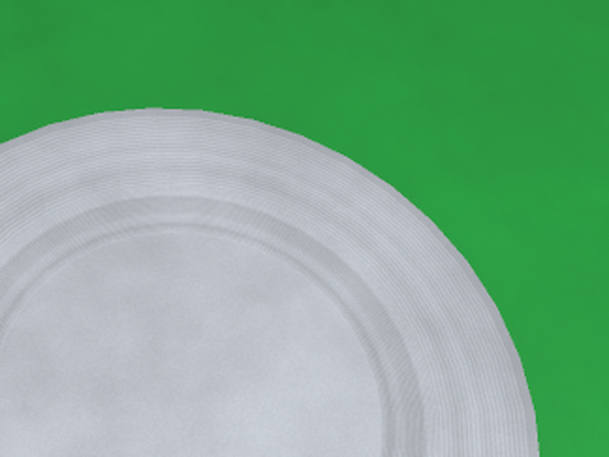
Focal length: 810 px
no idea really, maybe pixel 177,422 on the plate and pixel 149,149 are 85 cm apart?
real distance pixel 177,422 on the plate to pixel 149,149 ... 9.9 cm
